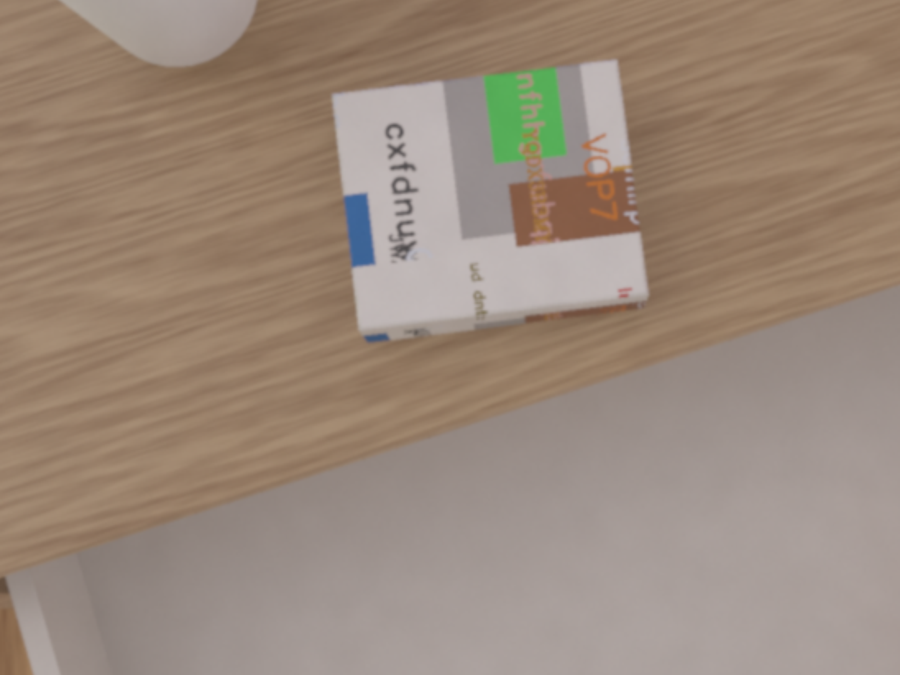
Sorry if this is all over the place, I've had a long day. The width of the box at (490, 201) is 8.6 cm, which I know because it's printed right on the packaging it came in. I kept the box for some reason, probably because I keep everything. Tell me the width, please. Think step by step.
Actual size ≈ 8.6 cm (your figure)
So the width is 8.6 cm.
